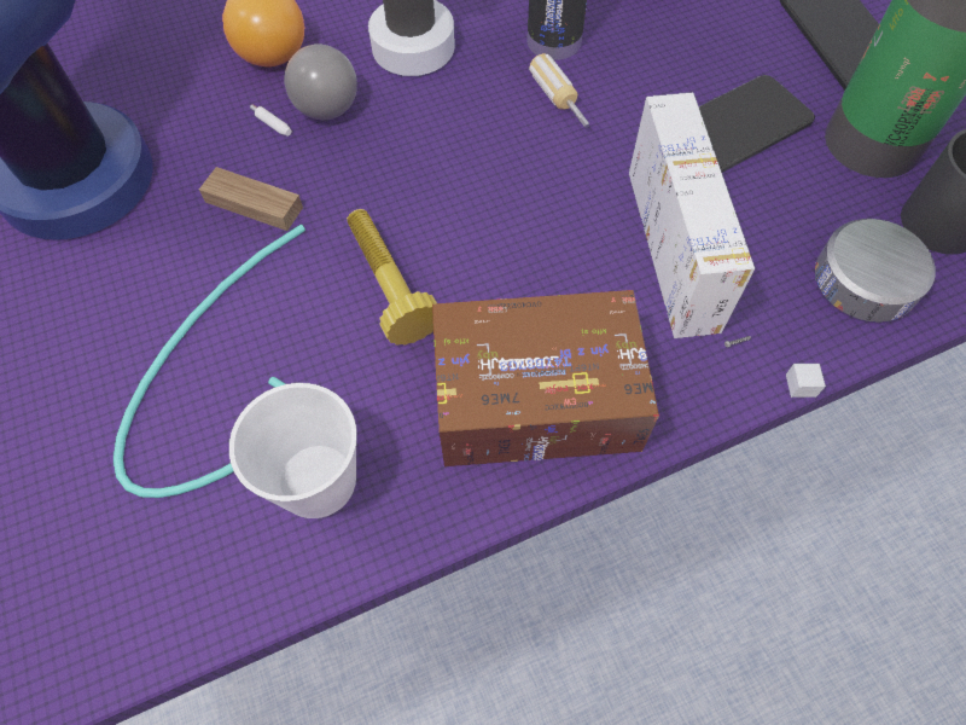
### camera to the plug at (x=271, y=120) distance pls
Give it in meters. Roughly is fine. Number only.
0.73

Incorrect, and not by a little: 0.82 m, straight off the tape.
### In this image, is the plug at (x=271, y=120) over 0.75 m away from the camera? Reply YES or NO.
YES

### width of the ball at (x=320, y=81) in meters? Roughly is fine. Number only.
0.07

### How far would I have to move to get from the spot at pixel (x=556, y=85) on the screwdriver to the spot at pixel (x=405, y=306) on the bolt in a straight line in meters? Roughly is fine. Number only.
0.33

